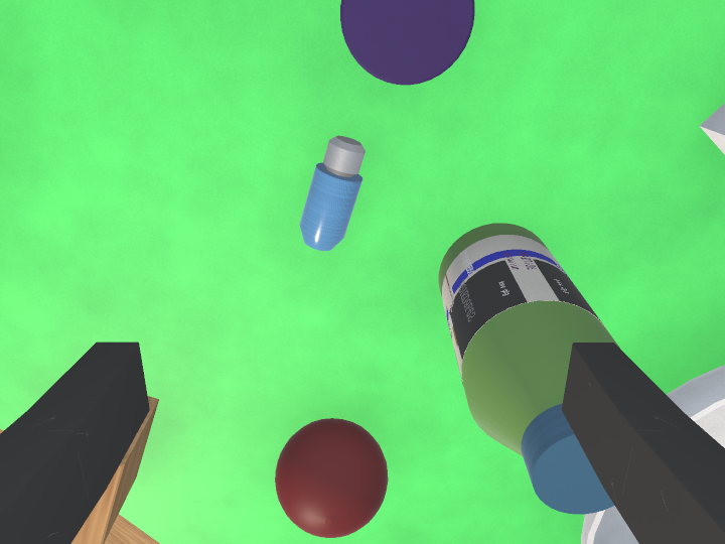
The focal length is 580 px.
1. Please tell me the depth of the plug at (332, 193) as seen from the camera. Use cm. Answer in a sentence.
The range from the camera to the plug at (332, 193) is 24cm.
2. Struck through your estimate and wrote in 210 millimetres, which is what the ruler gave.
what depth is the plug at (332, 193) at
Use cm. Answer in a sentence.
The range from the camera to the plug at (332, 193) is 21cm.
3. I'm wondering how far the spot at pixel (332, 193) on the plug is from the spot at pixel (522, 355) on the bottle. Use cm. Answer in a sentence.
The vector from the spot at pixel (522, 355) on the bottle to the spot at pixel (332, 193) on the plug has a length of 9cm.
